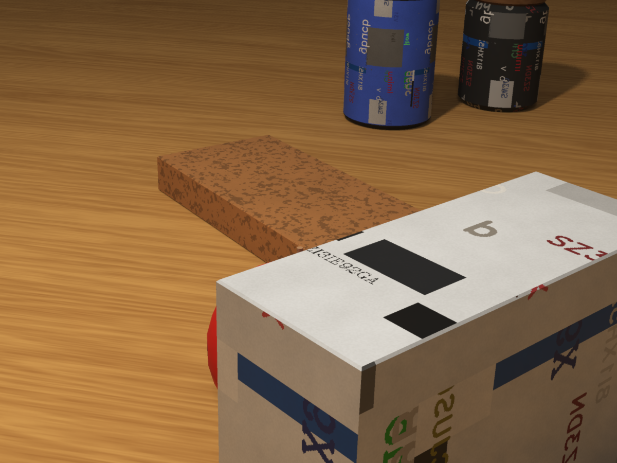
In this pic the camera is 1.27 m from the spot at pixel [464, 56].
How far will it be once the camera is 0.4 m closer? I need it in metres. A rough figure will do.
It works out to 0.87 m.
